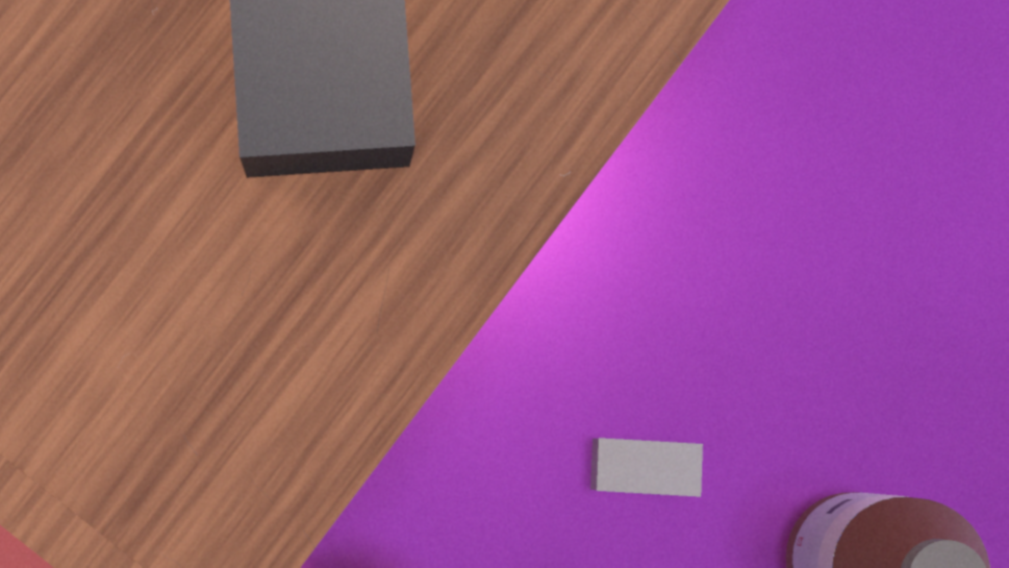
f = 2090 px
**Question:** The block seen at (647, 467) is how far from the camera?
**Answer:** ~910 mm

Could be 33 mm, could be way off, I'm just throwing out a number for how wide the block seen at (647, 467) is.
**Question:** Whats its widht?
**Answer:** ~22 mm

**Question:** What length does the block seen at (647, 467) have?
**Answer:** ~48 mm

